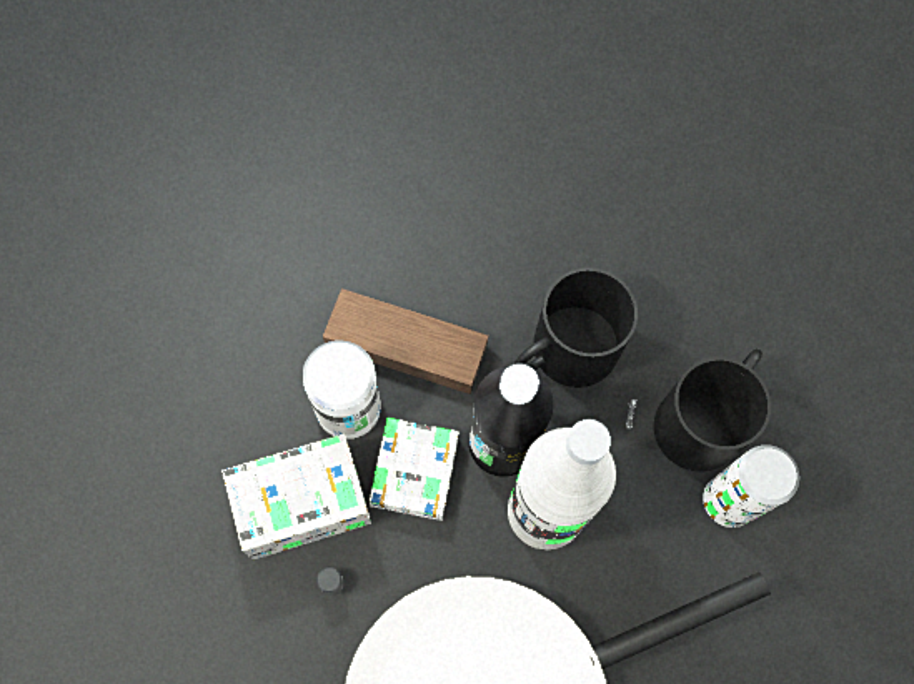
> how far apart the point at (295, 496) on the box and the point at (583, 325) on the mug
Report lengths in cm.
Going straight from the point at (295, 496) on the box to the point at (583, 325) on the mug covers 34.8cm.
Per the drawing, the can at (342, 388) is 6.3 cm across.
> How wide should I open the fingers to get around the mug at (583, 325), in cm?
The true width of the mug at (583, 325) is 10.1cm.
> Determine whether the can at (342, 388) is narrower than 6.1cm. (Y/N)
N.
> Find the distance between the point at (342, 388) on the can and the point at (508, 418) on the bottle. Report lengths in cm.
The vector from the point at (342, 388) on the can to the point at (508, 418) on the bottle has a length of 16.9cm.
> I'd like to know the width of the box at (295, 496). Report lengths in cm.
The box at (295, 496) measures 12.4cm across.
